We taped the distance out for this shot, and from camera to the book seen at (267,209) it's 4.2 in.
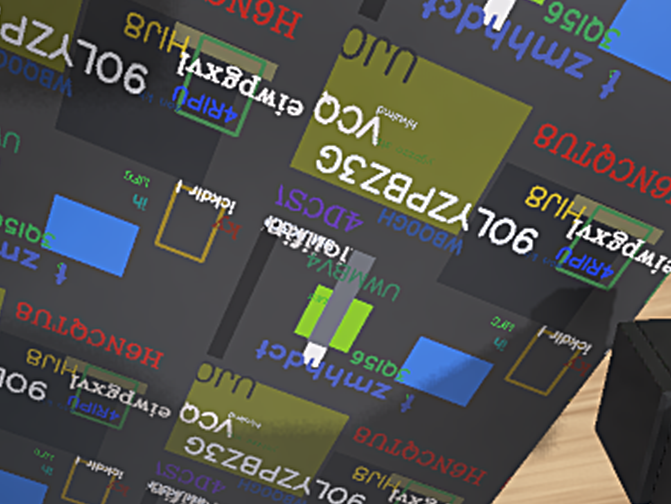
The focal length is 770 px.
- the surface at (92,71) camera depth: 3.8 in
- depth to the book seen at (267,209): 4.2 in
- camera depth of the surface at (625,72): 3.8 in
